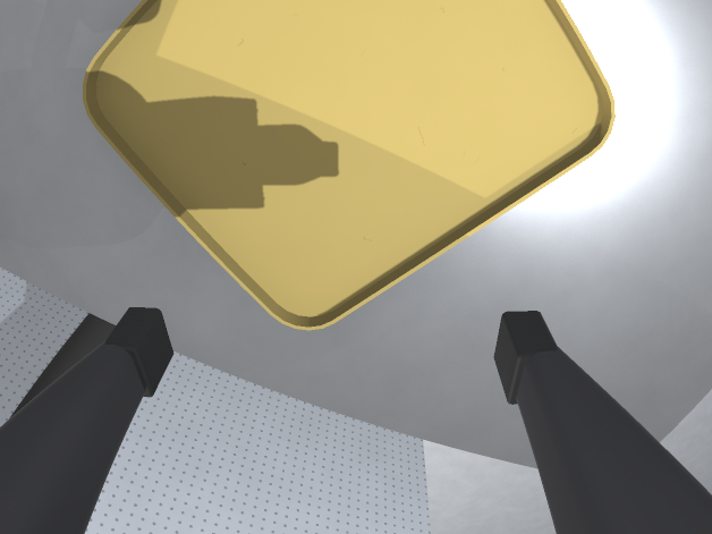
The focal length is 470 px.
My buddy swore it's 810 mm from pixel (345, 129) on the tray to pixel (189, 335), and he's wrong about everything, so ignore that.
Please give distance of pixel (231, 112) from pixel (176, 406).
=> 530 mm.
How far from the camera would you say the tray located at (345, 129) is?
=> 199 mm.
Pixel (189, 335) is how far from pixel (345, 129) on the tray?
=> 152 mm.
